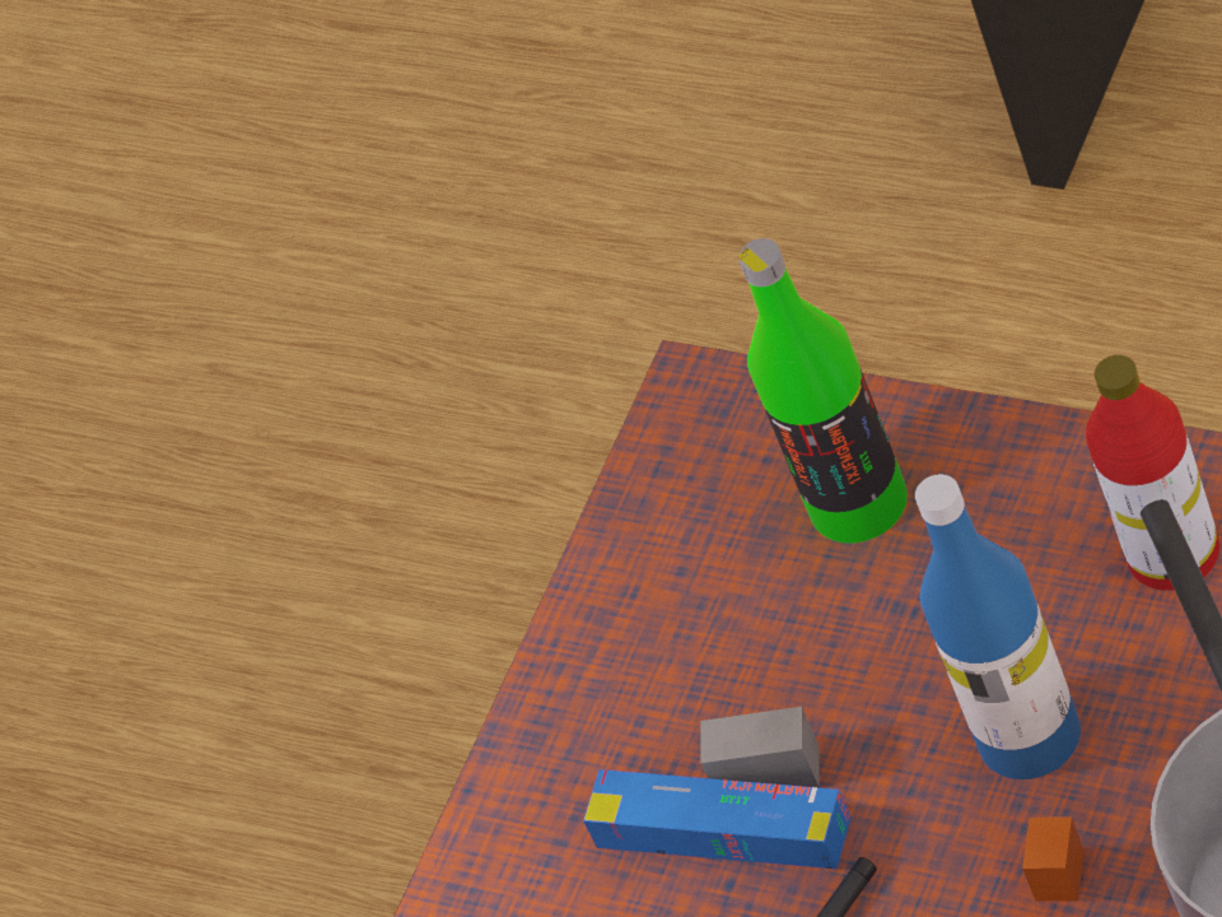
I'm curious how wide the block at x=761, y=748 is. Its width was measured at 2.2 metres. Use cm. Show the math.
2.2 metres can't be right, so I'll go by the picture.
Depth ~ 370.3 cm
Endpoints: (759, 712), (759, 782)
Size in pixels = 782 - 712 = 70 px
Focal length ~ 5160 px
True size = depth * size in pixels / focal length = 370.3 * 70 / 5160 = 5.0 cm
